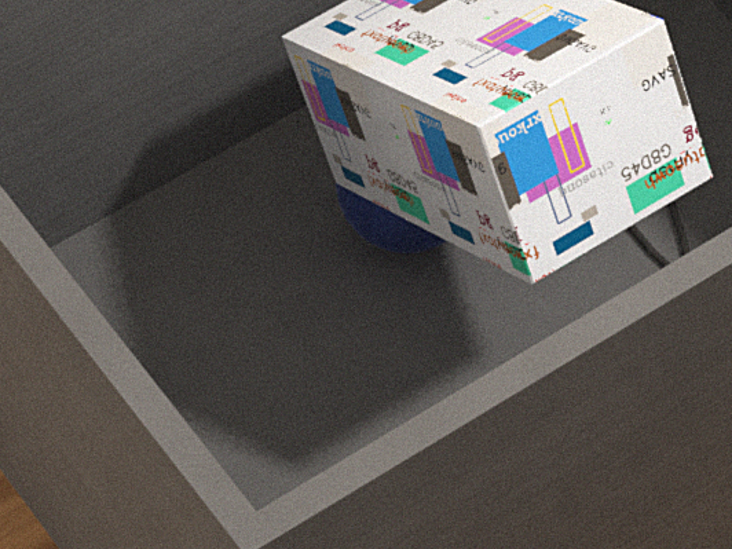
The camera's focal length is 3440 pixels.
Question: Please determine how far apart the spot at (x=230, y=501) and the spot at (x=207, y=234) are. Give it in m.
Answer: 0.343 metres

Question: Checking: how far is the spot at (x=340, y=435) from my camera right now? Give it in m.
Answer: 1.418 metres

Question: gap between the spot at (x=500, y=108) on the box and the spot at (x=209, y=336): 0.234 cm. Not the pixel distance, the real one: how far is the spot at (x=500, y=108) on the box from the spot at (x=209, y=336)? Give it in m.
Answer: It looks closer to 0.234 metres, so I'd double-check that 0.234 cm.

